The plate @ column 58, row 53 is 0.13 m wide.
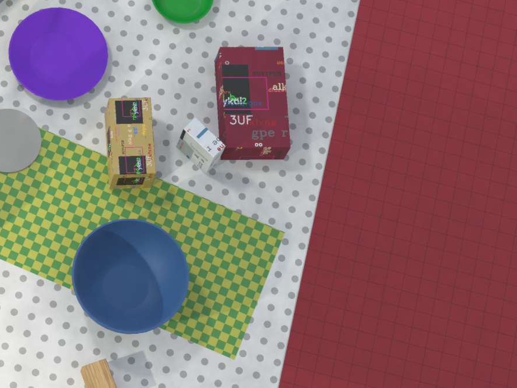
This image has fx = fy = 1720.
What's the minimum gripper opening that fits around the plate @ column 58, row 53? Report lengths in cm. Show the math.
Real span = 13.0 cm (from the question)
So the width is 13.0 cm.
